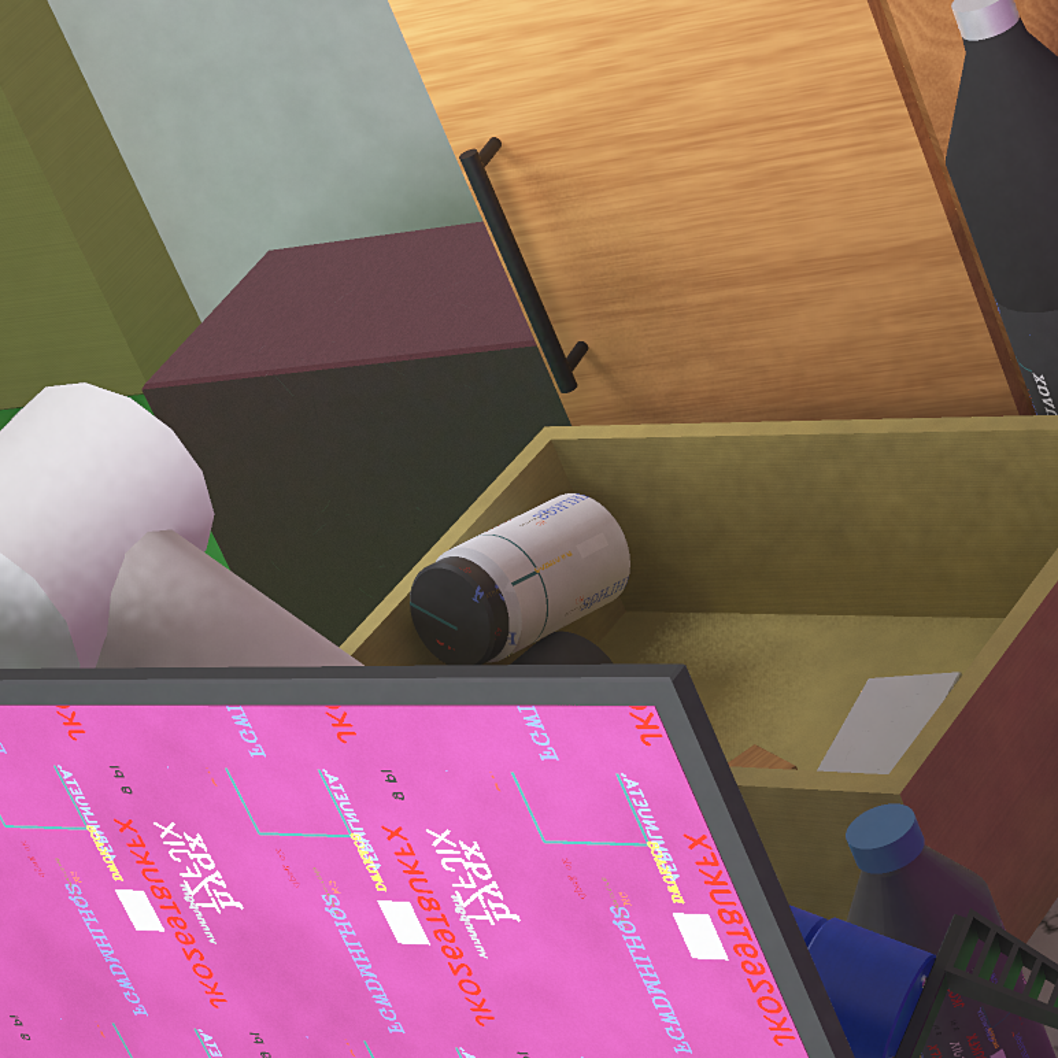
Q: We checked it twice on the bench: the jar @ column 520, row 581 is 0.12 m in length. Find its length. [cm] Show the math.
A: Real size = 12.0 cm (given)
Answer: 12.0 cm
